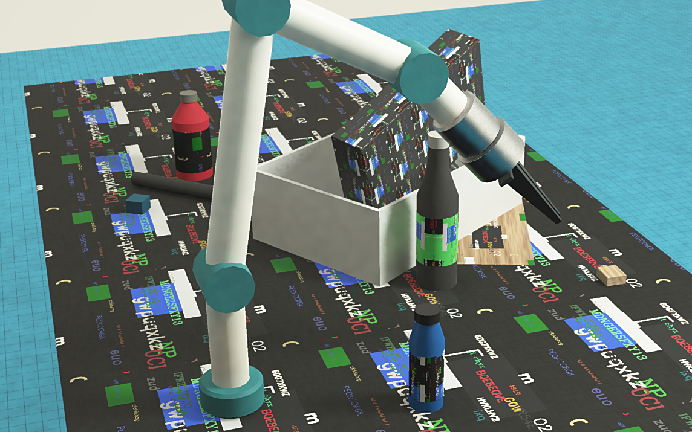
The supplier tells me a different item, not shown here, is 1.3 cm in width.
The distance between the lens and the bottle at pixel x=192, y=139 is 198 cm.
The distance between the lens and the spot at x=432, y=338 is 131 cm.
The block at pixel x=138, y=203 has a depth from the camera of 188 cm.
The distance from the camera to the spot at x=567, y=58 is 556 cm.
